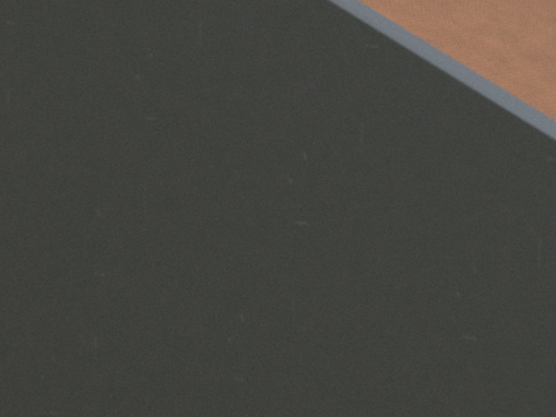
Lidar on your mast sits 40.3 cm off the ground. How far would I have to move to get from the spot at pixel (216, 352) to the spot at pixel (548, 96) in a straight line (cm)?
317.1 cm
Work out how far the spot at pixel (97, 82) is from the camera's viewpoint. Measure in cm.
53.8 cm
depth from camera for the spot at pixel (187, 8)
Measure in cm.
51.1 cm
